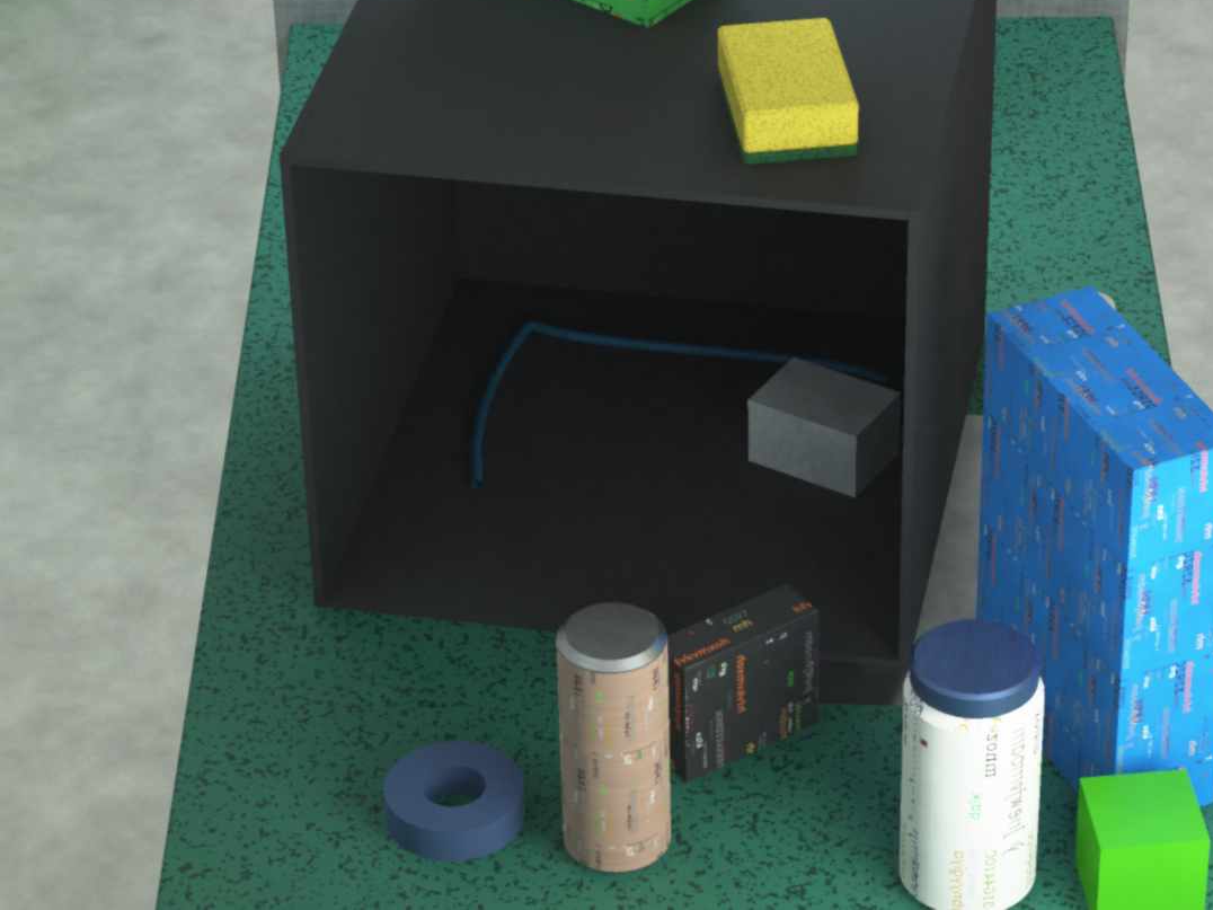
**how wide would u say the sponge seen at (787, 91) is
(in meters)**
about 0.06 m

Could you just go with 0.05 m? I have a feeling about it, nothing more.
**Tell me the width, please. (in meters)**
about 0.06 m

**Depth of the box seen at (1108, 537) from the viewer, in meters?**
about 2 m

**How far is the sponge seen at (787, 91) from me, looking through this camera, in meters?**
about 2.07 m

